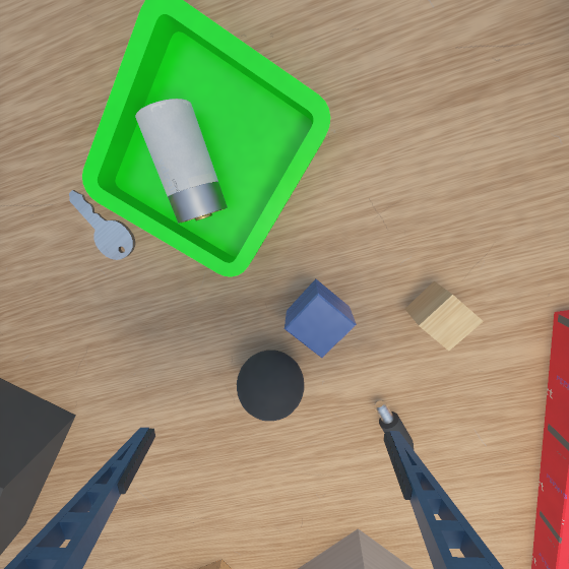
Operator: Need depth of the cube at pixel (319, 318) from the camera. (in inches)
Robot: around 6.2 inches
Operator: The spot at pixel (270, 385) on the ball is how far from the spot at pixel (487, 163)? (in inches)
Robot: around 6.3 inches
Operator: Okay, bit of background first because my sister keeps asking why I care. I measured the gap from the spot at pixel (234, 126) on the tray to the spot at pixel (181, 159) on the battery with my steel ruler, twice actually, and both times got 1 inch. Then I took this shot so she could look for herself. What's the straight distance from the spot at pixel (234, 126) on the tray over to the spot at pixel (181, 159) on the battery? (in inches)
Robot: 1 inch
